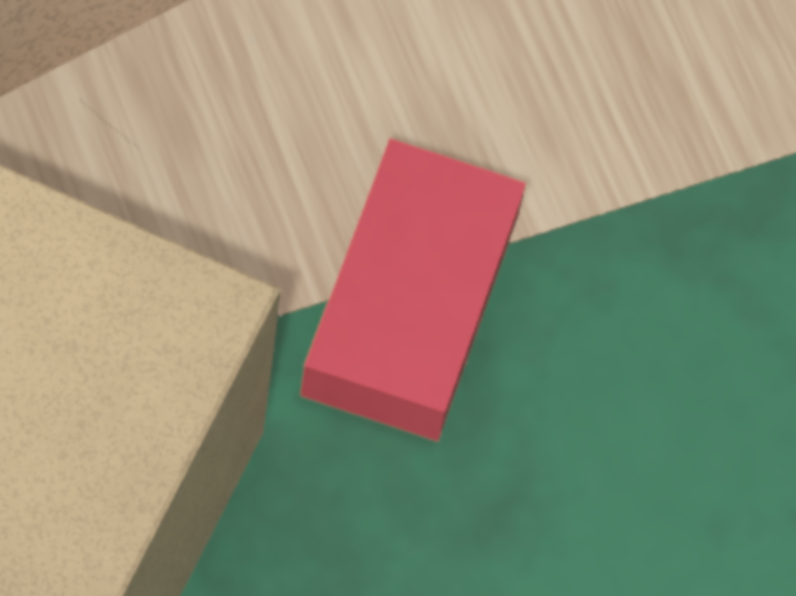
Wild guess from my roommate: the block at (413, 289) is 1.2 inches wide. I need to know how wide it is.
1 inch.
